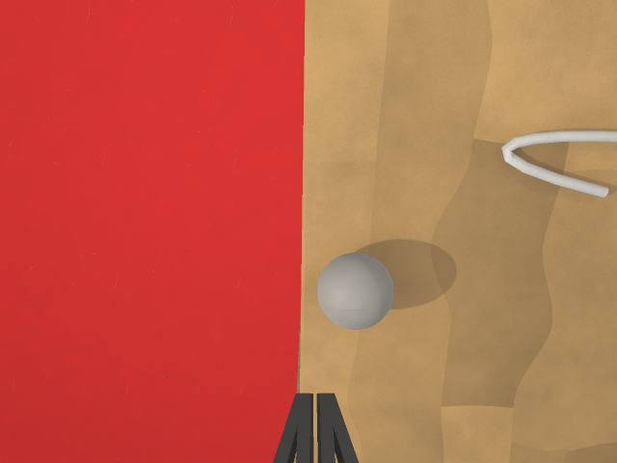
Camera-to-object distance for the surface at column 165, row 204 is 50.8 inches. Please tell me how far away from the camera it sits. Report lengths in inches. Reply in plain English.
You said it's 50.8 inches.
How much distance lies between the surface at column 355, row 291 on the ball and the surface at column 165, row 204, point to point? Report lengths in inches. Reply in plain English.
I get 44.4 inches.
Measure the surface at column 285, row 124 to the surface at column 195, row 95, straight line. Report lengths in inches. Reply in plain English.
I get 9.7 inches.
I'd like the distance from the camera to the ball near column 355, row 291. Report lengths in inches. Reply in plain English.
The depth is 9.9 inches.
